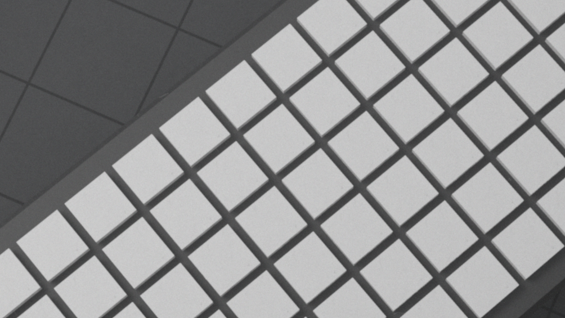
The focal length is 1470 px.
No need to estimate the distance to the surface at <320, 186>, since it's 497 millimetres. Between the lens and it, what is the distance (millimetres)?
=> 497
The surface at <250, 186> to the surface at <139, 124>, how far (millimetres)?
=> 45
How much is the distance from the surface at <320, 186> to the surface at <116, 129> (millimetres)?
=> 78
